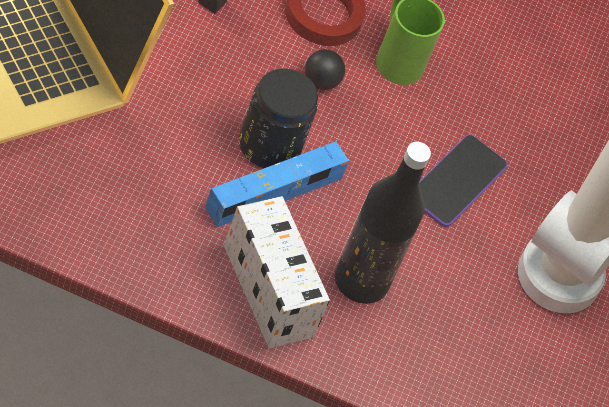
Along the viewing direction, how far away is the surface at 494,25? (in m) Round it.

I'd estimate 3.6 metres.

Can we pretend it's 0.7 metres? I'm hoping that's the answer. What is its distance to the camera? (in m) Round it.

It's roughly 3.6 metres from the lens.

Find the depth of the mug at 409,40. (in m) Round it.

I'd estimate 3.4 metres.

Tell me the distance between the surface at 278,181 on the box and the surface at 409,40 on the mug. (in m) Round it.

They're about 0.3 metres apart.

